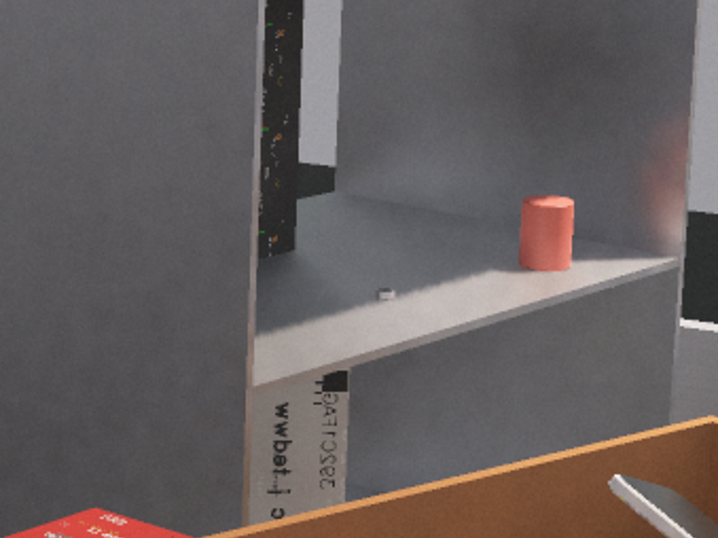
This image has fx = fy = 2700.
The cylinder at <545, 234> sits 5.5 ft from the camera.
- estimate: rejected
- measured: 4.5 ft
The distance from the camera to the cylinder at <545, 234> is 4.5 ft.
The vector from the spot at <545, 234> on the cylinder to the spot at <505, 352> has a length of 0.5 ft.
